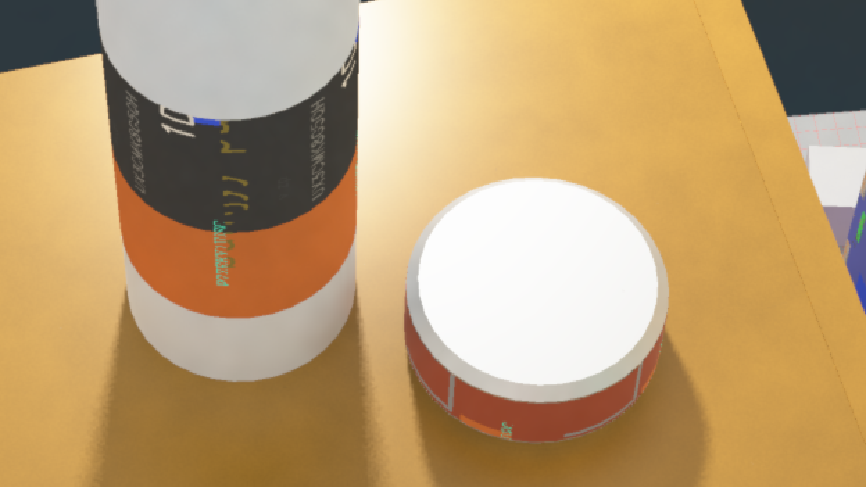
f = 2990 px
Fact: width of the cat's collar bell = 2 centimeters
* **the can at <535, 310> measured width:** 8.3 centimeters.
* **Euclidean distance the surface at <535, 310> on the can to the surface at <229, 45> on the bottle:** 17.7 centimeters.
